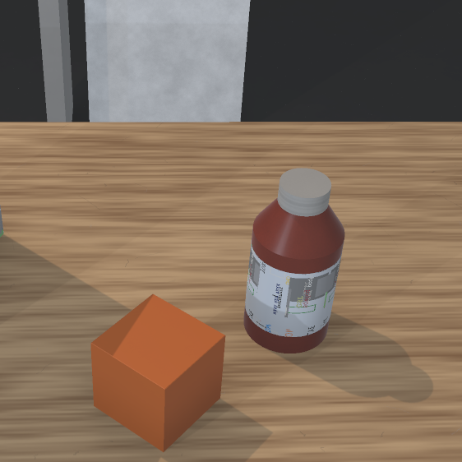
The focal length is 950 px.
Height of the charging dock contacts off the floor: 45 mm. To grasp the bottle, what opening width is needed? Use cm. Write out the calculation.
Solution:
Distance ≈ 57.2 cm
Opposite edges: (250, 253), (339, 268)
Size in the image = √((339 - 250)² + (268 - 253)²) = 90 px
Physical size = distance × size in the image / focal length = 57.2 × 90 / 950 = 5.4 cm
